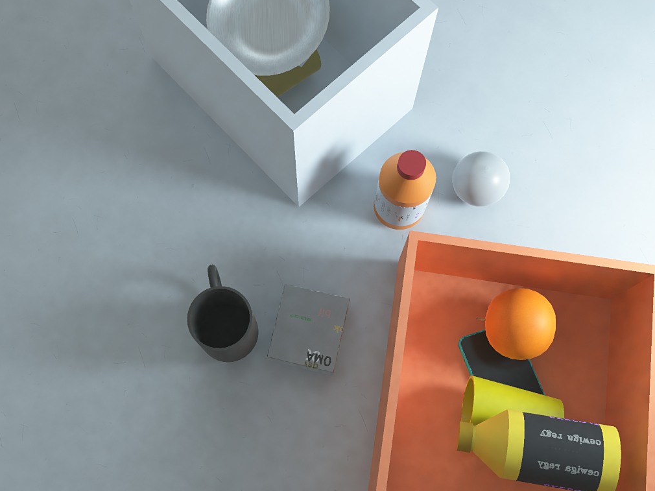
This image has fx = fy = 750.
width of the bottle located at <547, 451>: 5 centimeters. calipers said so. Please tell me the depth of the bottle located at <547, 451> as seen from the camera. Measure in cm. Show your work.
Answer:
Physical size = 5.0 cm (your figure)
Endpoints: (533, 483), (544, 415)
Apparent size = √((544 - 533)² + (483 - 415)²) = 69 px
Depth = focal length · physical size / apparent size = 750 · 5.0 / 69 = 54.3 cm
